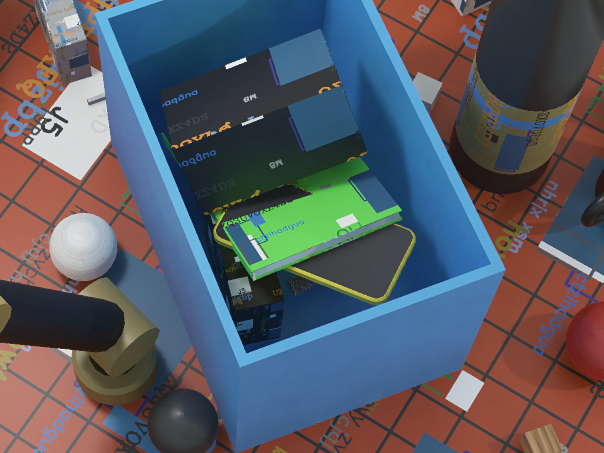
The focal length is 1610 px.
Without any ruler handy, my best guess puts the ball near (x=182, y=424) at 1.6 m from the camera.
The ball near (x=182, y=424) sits 1.3 m from the camera.
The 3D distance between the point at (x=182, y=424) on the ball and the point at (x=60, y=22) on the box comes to 0.4 m.
